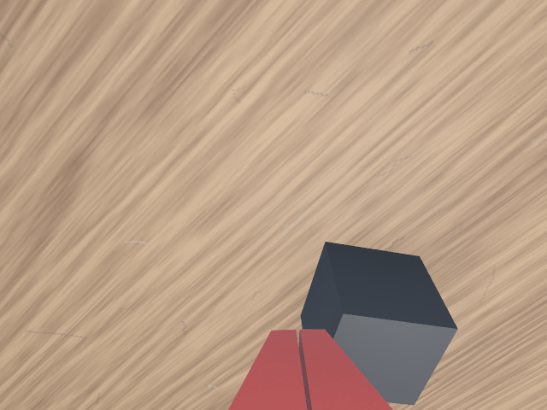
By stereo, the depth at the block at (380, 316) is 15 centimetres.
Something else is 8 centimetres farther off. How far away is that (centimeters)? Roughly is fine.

23 centimetres.

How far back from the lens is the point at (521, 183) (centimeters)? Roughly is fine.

17 centimetres.

